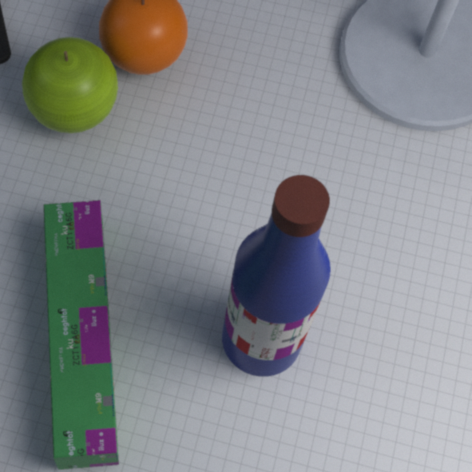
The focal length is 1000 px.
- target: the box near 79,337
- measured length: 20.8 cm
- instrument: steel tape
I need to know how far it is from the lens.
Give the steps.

True span = 20.8 cm (from the question)
Opposite edges: (69, 202), (86, 466)
Span in pixels = sqrt((86 - 69)^2 + (466 - 202)^2) = 265 px
Depth = focal length * true span / span in pixels = 1000 * 20.8 / 265 = 78.5 cm
